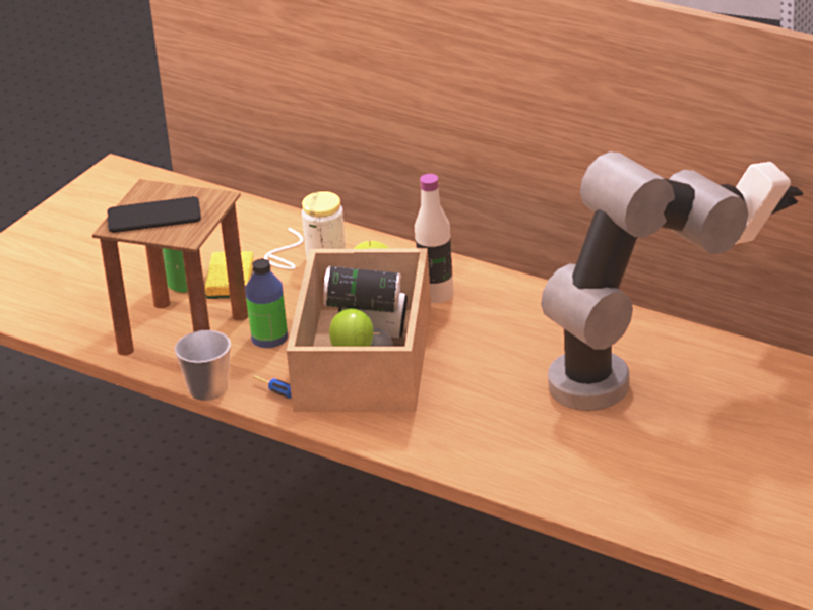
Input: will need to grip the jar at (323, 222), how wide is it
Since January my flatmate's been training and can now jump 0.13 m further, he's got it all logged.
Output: about 0.07 m
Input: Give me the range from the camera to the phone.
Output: about 3.92 m
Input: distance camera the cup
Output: about 3.85 m
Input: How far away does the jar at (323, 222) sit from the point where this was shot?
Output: about 4.15 m
